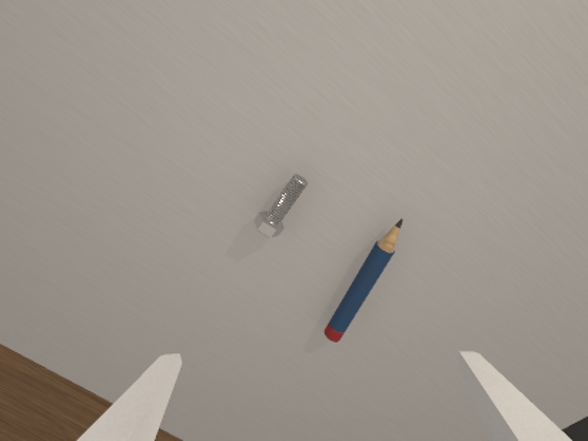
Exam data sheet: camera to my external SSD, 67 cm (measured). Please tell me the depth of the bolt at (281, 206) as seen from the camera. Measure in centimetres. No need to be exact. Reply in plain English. It's about 22 cm away.
